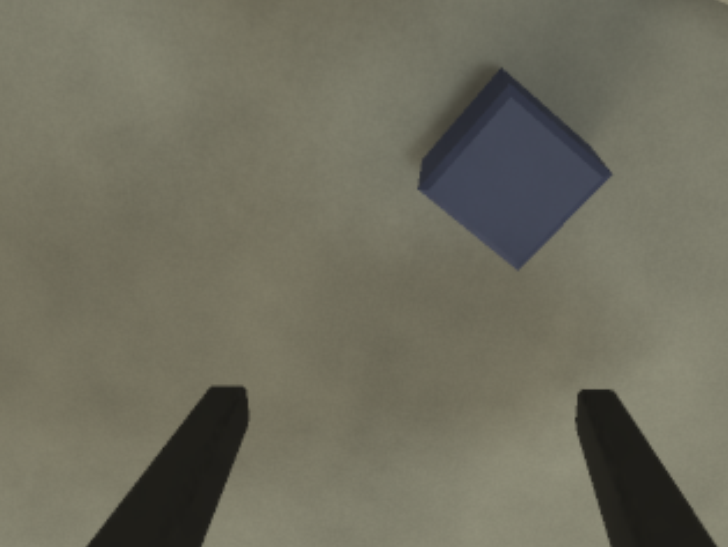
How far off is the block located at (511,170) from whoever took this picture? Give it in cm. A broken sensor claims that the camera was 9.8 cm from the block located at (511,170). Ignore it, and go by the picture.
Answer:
12 cm
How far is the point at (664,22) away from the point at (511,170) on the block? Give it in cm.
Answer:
4.4 cm
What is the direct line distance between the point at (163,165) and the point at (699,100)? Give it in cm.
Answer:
10.8 cm
